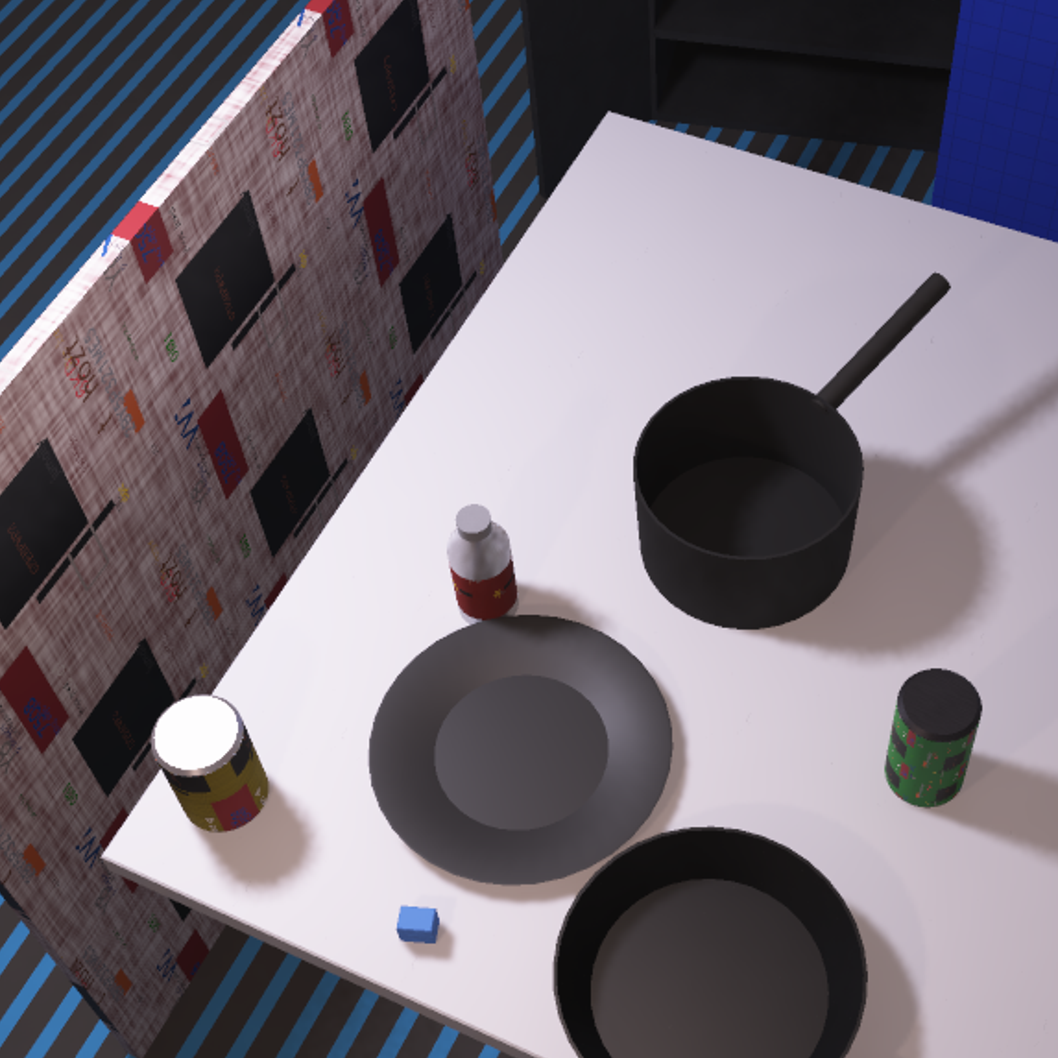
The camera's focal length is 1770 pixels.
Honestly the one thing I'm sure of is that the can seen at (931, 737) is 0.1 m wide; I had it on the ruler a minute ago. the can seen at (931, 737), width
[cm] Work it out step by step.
True size = 10.0 cm (as stated)
There's nothing to calculate: the width is 10.0 cm.
